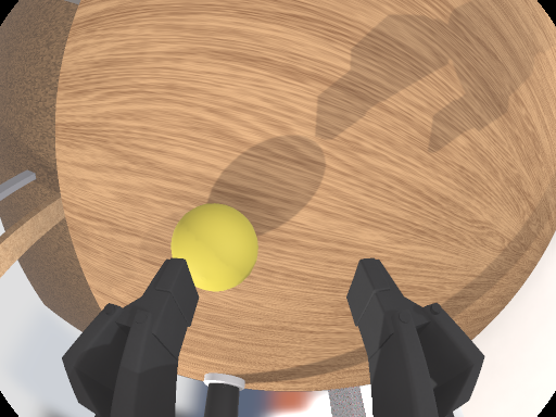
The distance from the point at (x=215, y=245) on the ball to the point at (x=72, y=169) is 17.4 cm.
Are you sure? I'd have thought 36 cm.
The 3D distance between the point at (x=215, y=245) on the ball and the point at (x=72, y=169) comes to 17.4 cm.
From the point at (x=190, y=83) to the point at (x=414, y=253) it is 24 cm.
